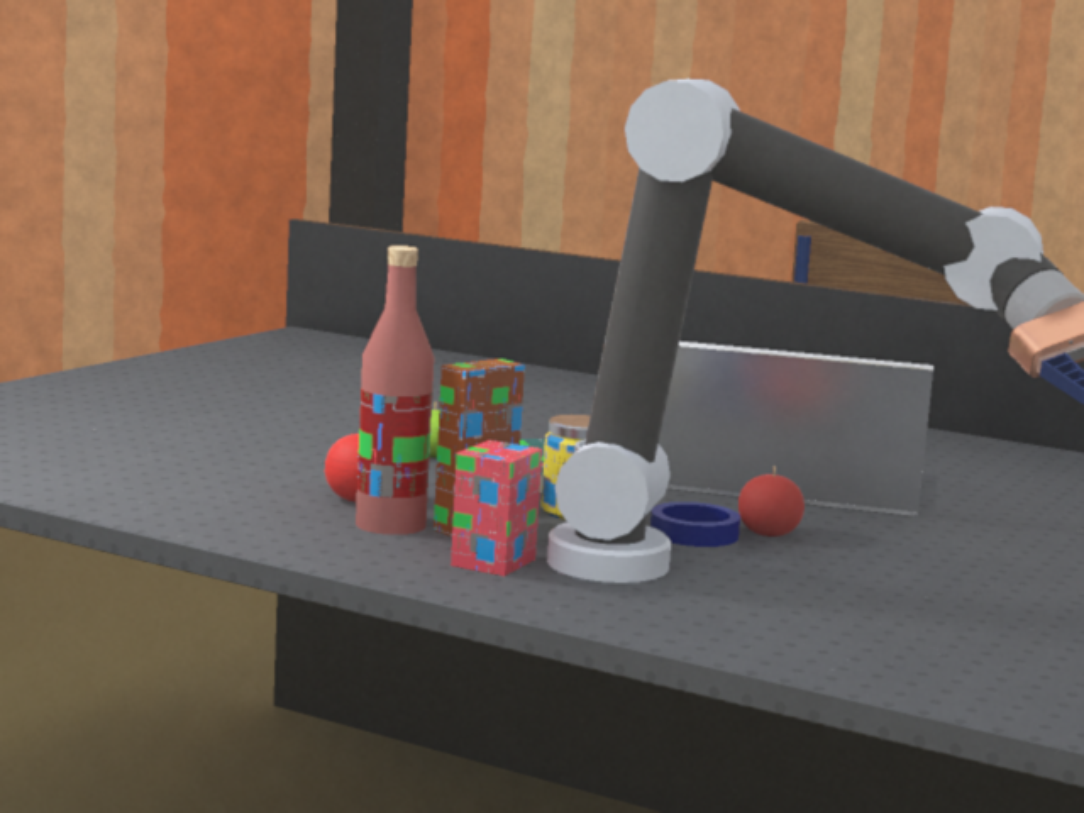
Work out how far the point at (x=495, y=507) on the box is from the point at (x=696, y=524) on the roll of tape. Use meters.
The direct distance between the point at (x=495, y=507) on the box and the point at (x=696, y=524) on the roll of tape works out to 0.27 meters.
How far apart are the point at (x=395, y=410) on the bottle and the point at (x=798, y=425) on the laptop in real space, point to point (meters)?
The straight-line distance between the point at (x=395, y=410) on the bottle and the point at (x=798, y=425) on the laptop is 0.49 meters.
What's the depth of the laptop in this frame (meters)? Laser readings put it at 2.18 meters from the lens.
The laptop has a depth from the camera of 2.18 meters.
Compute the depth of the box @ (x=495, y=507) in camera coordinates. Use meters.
The box @ (x=495, y=507) has a depth from the camera of 1.88 meters.
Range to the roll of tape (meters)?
Relative to the camera, the roll of tape sits at a depth of 2.04 meters.
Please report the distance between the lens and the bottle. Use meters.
The camera sees the bottle at a depth of 1.99 meters.
